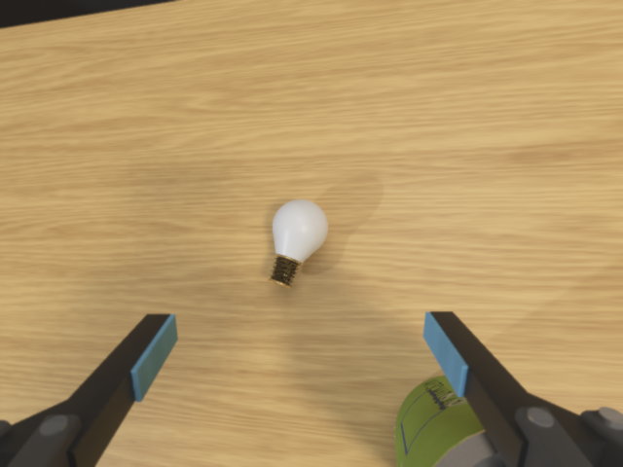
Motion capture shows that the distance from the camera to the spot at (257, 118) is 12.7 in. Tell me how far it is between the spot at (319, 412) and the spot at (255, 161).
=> approximately 8 in
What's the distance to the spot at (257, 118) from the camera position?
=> 12.7 in
